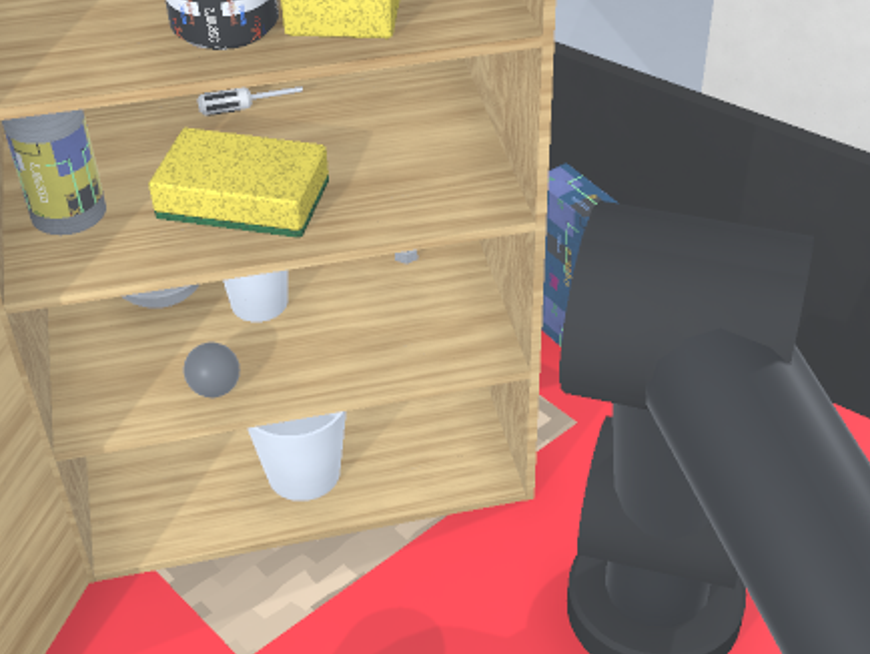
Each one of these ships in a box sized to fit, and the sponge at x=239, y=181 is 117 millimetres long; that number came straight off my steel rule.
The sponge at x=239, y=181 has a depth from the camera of 962 millimetres.
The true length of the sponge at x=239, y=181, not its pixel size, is 117 millimetres.
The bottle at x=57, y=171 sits 934 millimetres from the camera.
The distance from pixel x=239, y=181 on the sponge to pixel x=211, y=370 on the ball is 154 millimetres.
